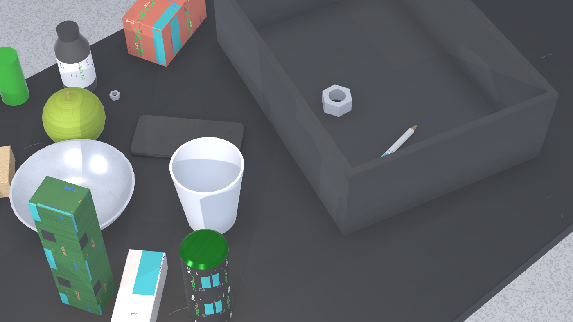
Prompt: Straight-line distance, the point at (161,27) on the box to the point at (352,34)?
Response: about 11.5 inches

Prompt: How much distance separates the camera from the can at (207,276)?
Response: about 39.2 inches

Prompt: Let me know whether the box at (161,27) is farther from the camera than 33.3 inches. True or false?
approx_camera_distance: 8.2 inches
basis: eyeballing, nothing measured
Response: true

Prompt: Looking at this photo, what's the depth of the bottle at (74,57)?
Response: about 49.9 inches

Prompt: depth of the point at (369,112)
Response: about 51.3 inches

